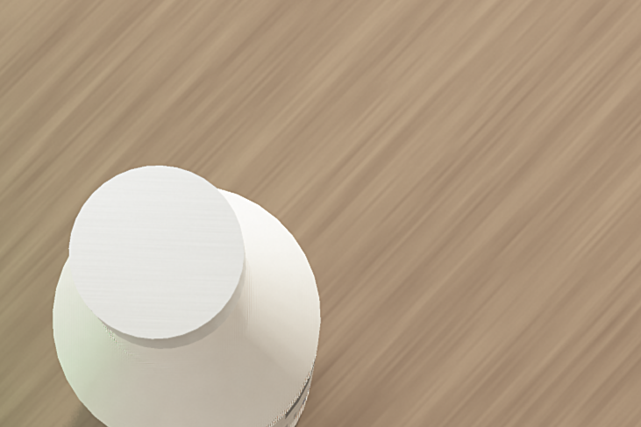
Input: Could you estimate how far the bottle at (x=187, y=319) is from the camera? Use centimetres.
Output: About 29.4cm
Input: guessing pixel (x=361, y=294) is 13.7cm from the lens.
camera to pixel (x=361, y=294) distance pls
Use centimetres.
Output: About 52.8cm
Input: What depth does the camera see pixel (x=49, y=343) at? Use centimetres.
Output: About 52.4cm
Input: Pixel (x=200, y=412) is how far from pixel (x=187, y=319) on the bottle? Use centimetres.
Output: About 7.5cm
